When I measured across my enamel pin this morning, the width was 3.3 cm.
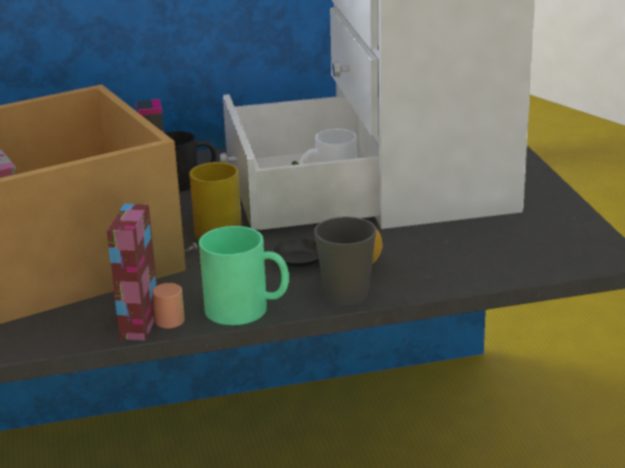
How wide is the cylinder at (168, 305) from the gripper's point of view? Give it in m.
approx. 0.04 metres
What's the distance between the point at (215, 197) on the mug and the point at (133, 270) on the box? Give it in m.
approx. 0.31 metres
